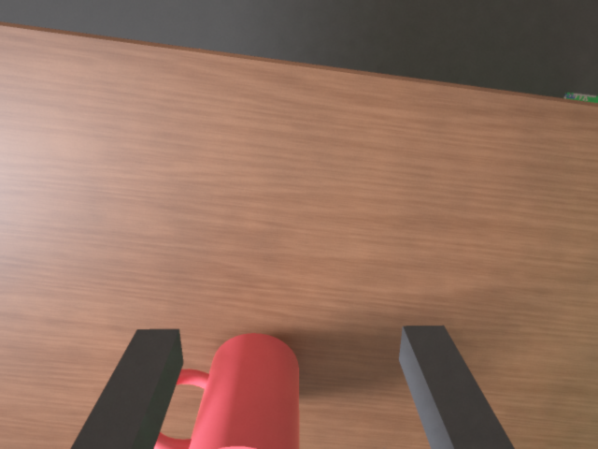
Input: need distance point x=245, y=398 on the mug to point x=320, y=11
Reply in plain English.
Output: Roughly 73.4 centimeters.
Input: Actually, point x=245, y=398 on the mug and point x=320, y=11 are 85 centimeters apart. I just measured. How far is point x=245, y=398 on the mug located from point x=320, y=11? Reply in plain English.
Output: I get 85 centimeters.
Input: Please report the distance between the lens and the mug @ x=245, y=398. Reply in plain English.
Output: Depth: 28.9 centimeters.
